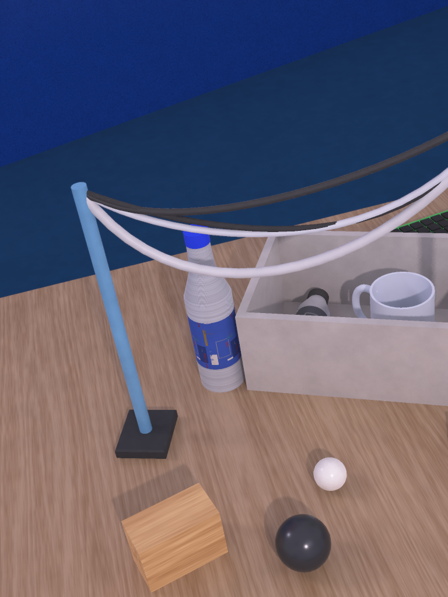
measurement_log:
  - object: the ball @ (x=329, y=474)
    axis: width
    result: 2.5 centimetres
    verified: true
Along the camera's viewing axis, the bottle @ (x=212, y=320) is 71.5 centimetres out.
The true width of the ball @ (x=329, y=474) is 2.5 centimetres.
